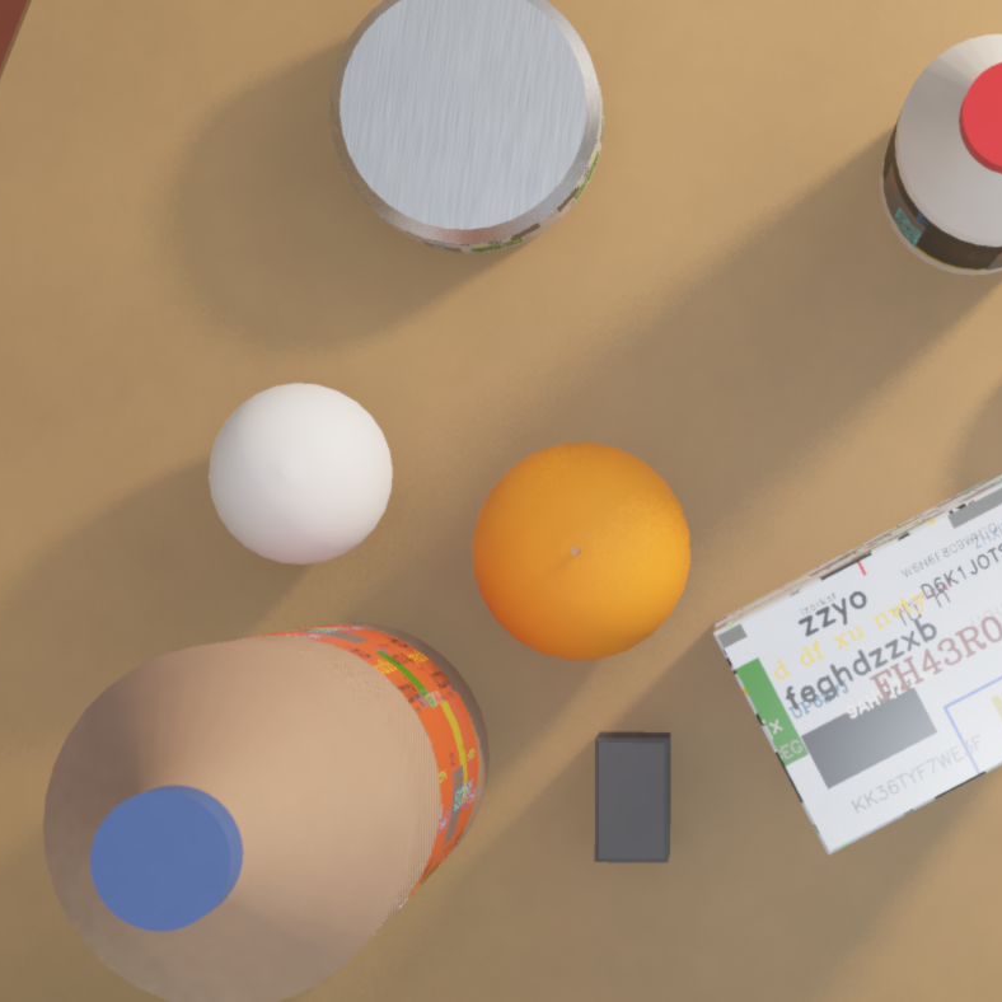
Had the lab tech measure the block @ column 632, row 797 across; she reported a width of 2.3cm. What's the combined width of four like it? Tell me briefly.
Going by the figure you gave, it's 9.2cm.
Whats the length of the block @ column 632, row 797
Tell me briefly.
It's 4cm long.
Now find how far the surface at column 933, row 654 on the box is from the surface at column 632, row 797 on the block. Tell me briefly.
Straight line: 17cm.
